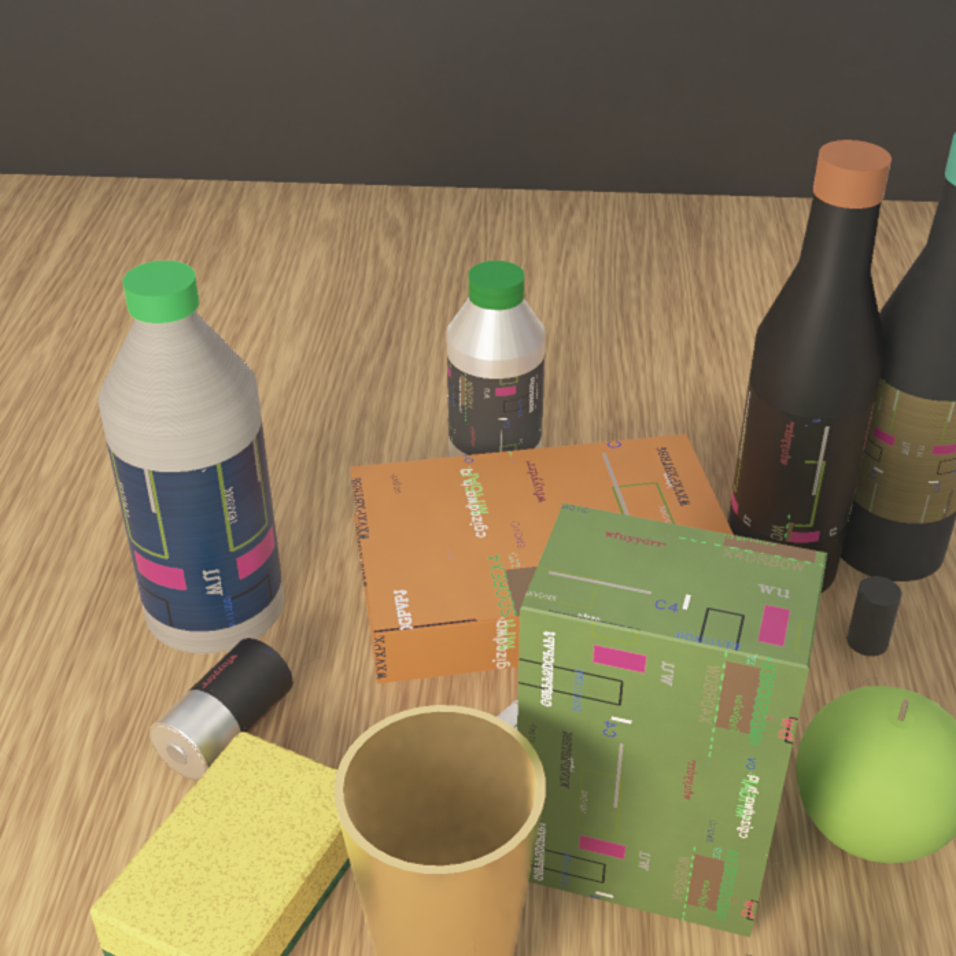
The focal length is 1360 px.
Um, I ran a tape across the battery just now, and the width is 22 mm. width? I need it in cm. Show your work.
Real size: about 2.2 cm (given)
So the width is 2.2 cm.
